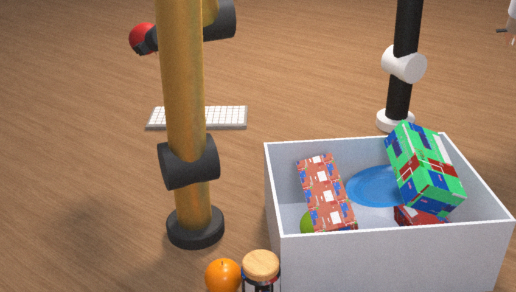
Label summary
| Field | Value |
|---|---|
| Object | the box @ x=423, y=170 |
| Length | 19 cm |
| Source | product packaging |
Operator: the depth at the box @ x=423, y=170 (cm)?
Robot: around 82.6 cm
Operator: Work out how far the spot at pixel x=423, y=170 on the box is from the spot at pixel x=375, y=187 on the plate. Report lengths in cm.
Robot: around 15.7 cm
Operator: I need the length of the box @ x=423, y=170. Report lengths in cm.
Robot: 19 cm
